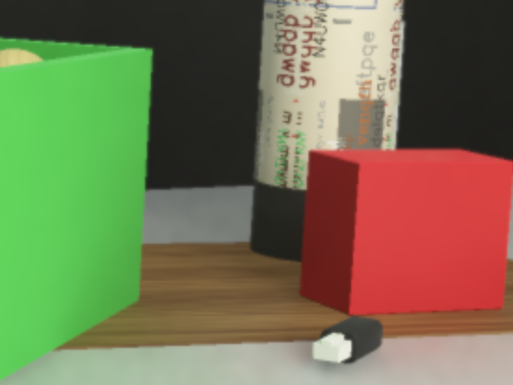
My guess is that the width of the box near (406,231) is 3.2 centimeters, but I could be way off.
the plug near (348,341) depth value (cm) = 77.1
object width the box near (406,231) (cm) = 9.9
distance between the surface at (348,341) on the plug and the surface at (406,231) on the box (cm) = 11.8
